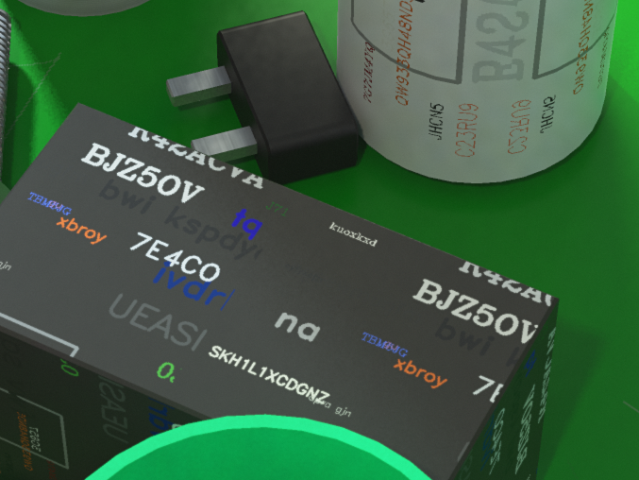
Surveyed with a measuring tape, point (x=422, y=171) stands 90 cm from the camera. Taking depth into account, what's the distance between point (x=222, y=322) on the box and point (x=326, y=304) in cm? It comes to 2.9 cm.
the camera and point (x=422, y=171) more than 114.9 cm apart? no
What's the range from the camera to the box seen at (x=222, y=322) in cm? Depth: 74.2 cm.
